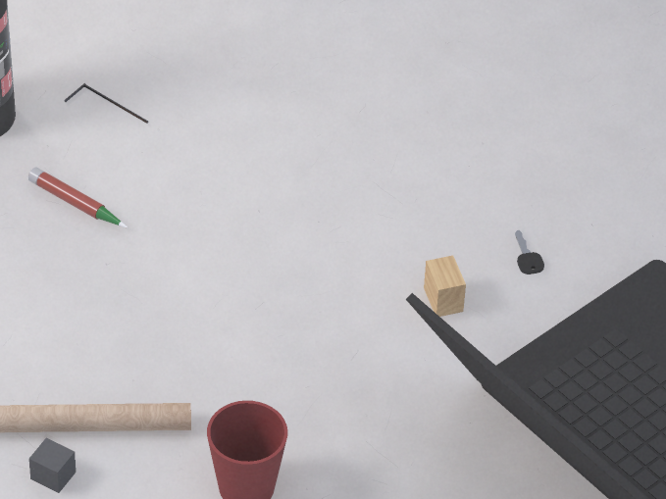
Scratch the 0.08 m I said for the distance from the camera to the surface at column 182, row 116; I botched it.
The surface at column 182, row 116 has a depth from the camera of 2.81 m.
